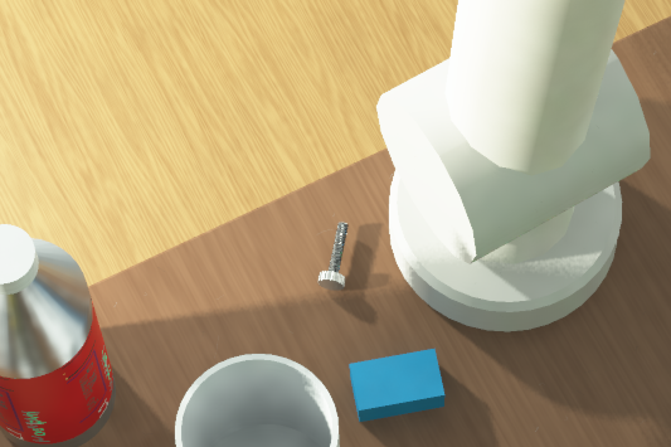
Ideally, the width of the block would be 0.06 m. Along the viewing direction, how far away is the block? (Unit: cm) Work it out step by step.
Actual size: about 3.0 cm
Endpoints: (392, 357), (402, 414)
Apparent size = sqrt((402 - 392)^2 + (414 - 357)^2) = 58 px
Focal length: about 2470 px
Distance from the camera = focal length * actual size / apparent size = 2470 * 3.0 / 58 = 127.8 cm
